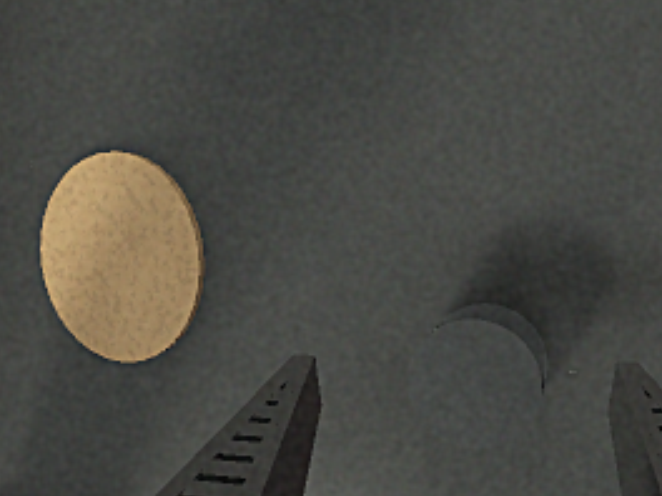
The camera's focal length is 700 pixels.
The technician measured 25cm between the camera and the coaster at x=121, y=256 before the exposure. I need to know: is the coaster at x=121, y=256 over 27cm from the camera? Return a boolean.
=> false
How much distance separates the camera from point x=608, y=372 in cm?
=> Depth: 19cm.
